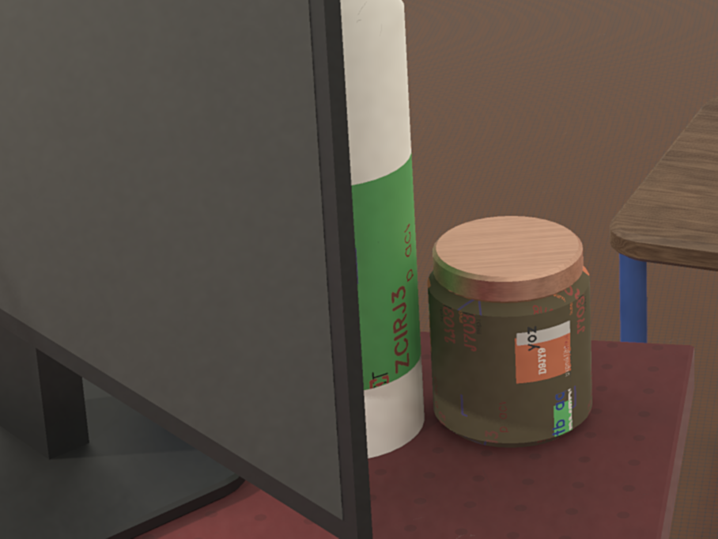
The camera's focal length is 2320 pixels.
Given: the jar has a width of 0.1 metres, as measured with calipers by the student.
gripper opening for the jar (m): 0.1
